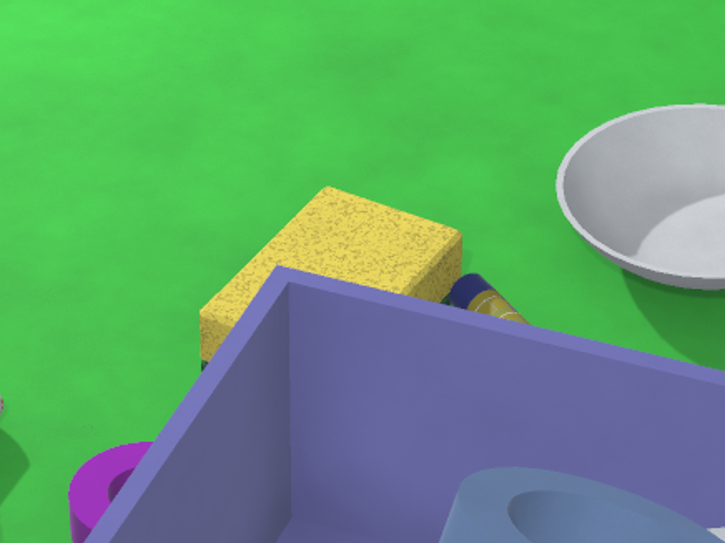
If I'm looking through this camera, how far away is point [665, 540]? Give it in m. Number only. 1.48
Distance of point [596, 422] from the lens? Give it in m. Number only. 1.59
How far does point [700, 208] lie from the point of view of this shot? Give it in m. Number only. 1.84
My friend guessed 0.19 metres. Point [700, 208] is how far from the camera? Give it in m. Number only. 1.84
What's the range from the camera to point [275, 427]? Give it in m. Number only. 1.63
